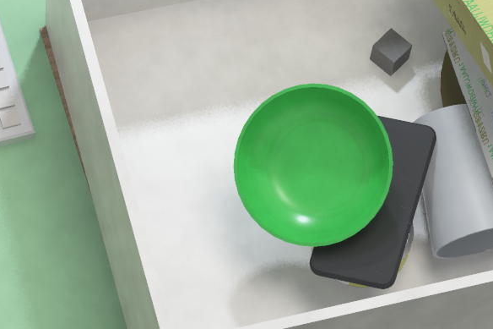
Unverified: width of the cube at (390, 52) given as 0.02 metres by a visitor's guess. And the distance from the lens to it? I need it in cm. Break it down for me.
Real span ≈ 3.0 cm
Edges: (377, 41), (403, 62)
Span in pixels = sqrt((403 - 377)^2 + (62 - 41)^2) = 33 px
Focal length ≈ 2710 px
Distance from the camera = focal length * real span / span in pixels = 2710 * 3.0 / 33 = 246.4 cm
